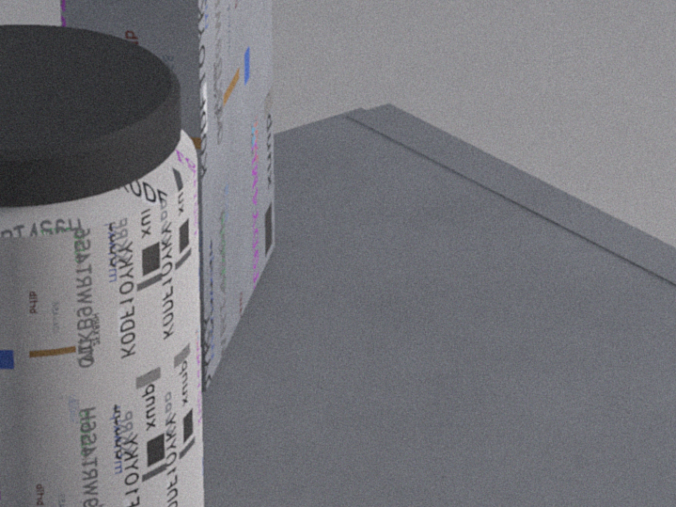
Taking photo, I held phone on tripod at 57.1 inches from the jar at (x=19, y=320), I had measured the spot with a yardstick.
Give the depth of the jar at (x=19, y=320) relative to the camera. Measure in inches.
The z-distance from the camera to the jar at (x=19, y=320) is 57.1 inches.

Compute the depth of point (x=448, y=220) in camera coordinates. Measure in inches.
In camera coordinates, point (x=448, y=220) has a depth of 70 inches.

